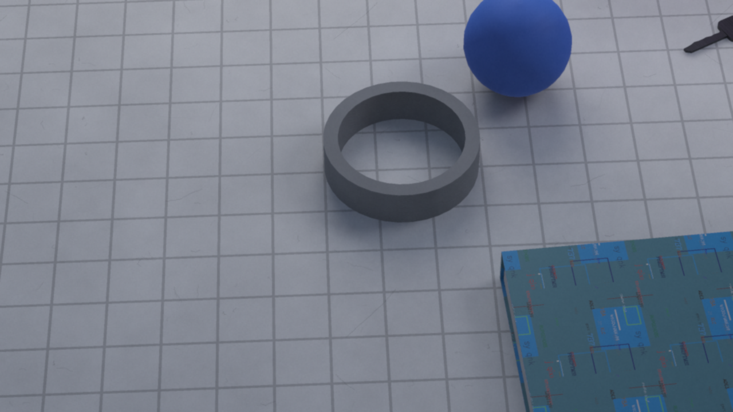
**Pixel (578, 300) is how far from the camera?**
1077 mm

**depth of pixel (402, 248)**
1135 mm

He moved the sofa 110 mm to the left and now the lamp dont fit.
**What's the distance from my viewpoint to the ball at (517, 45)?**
1167 mm

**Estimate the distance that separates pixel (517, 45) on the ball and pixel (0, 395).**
366 mm

